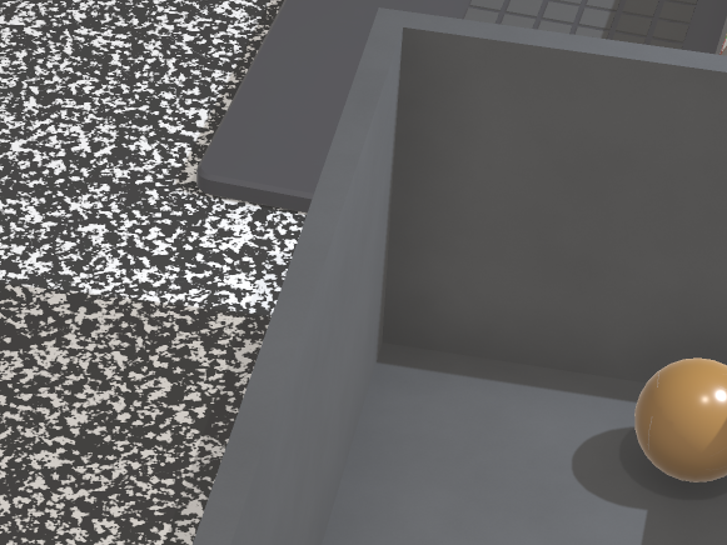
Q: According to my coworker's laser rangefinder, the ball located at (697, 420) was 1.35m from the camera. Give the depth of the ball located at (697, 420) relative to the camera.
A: 1.35m.
